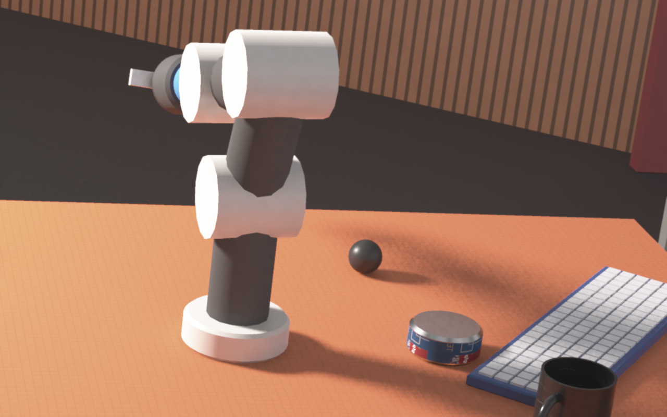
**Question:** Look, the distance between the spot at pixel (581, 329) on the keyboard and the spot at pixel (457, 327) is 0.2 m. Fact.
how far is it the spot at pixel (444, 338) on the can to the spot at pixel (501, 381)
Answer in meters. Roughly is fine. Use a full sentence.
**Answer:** In the real scene, the spot at pixel (444, 338) on the can and the spot at pixel (501, 381) are separated by 0.1 m, point to point.

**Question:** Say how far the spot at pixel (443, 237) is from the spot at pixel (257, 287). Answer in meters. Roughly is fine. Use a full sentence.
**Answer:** The distance from the spot at pixel (443, 237) to the spot at pixel (257, 287) is 0.6 m.

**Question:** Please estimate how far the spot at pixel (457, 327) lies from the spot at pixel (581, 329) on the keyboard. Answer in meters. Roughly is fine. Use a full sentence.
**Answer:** As the crow flies, the spot at pixel (581, 329) on the keyboard to the spot at pixel (457, 327) is 0.2 m.

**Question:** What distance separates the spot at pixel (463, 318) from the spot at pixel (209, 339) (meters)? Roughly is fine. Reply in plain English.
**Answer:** Straight-line distance, the spot at pixel (463, 318) to the spot at pixel (209, 339): 0.4 m.

